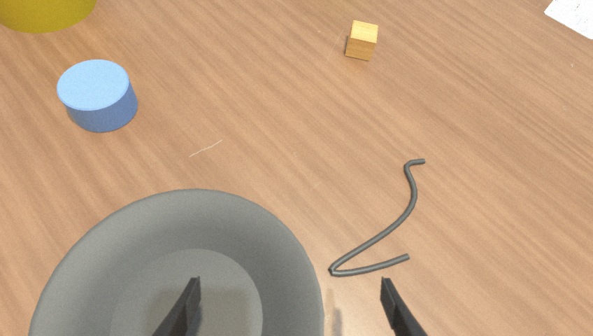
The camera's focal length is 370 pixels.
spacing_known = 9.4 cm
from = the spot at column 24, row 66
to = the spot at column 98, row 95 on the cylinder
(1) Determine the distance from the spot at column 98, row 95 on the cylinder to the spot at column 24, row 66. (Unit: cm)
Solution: 9.4 cm
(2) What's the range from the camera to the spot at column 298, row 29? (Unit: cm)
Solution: about 35.7 cm
